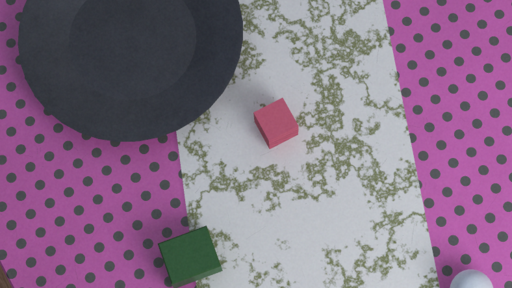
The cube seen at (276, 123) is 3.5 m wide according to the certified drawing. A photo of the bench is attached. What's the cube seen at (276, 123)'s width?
Roughly 3.5 centimetres. The 3.5 m figure must have the wrong number or unit.

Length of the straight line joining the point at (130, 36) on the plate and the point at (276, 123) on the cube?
18.1 centimetres

